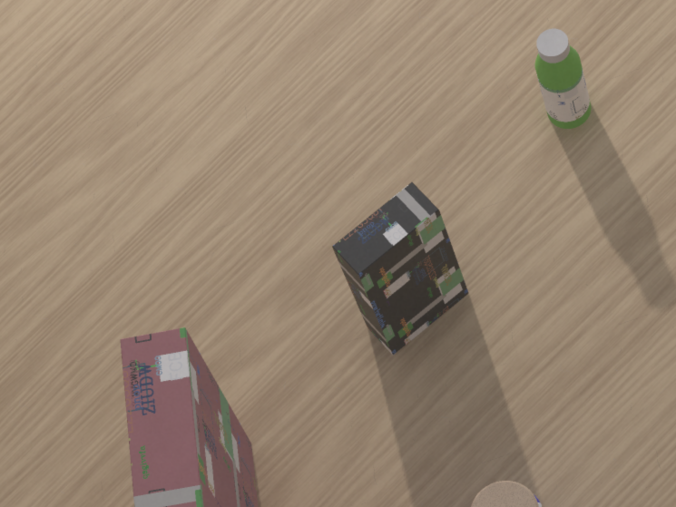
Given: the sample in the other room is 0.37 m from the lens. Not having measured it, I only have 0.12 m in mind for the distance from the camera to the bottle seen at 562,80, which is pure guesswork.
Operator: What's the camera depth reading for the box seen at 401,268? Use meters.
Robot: 2.72 m
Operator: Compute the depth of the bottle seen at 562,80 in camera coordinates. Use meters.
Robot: 2.82 m
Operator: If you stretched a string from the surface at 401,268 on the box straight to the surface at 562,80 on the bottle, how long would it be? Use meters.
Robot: 0.26 m
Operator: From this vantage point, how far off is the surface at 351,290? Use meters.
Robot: 2.78 m
